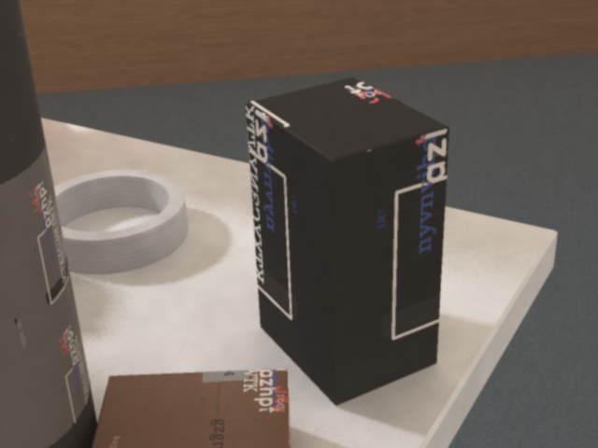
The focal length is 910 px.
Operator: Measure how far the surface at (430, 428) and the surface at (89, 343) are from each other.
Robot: ~18.8 centimetres
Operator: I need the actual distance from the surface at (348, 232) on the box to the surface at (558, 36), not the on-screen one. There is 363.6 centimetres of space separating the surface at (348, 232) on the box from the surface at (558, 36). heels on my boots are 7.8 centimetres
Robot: 363.6 centimetres
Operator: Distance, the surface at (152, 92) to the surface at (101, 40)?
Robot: It comes to 28.4 centimetres.
